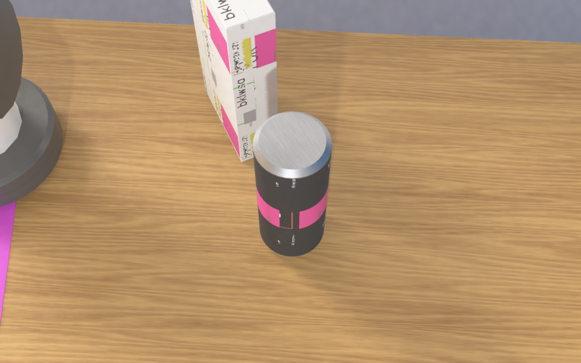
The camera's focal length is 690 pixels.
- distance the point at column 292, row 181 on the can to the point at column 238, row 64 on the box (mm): 102
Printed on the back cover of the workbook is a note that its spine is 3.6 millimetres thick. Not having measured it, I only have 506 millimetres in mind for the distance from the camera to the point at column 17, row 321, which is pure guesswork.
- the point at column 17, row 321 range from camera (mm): 535
